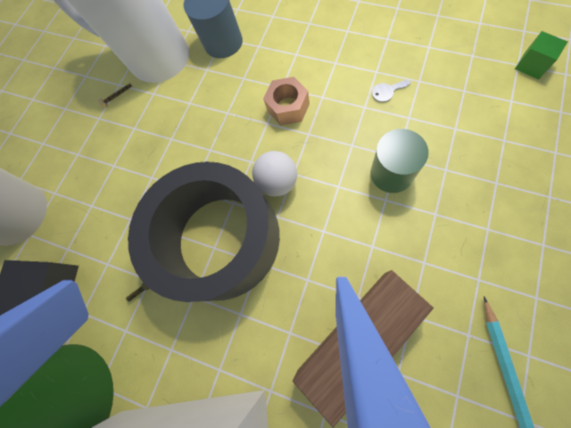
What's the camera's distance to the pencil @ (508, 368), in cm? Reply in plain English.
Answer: Depth: 19 cm.
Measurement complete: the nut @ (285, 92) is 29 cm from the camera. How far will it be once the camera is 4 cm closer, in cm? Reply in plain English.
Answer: That comes to 25 cm.
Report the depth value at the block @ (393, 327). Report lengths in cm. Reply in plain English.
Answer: 19 cm from the camera.
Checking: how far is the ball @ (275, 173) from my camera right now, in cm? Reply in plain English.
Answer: Depth: 23 cm.
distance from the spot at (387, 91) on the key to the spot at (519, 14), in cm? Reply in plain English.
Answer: Straight line: 17 cm.
